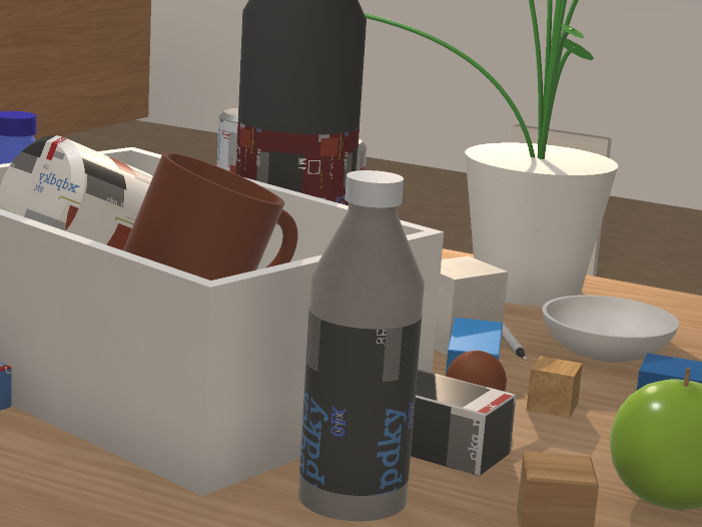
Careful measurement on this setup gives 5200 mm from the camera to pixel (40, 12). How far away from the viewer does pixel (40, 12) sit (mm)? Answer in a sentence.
The distance from the camera to pixel (40, 12) is 5200 mm.
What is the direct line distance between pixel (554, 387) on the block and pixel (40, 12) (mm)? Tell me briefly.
Straight-line distance, pixel (554, 387) on the block to pixel (40, 12): 4630 mm.
